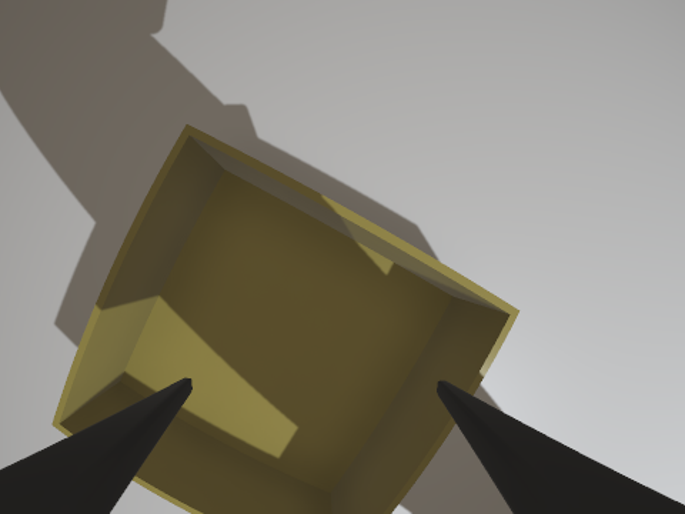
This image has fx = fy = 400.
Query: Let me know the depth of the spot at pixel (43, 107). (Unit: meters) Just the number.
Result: 0.252
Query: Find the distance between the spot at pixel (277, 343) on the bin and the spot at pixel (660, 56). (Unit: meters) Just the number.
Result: 0.486
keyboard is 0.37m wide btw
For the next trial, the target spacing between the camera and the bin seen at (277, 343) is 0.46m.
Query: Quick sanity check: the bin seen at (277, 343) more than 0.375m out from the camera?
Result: no
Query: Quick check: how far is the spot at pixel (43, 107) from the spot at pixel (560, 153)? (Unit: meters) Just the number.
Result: 0.434
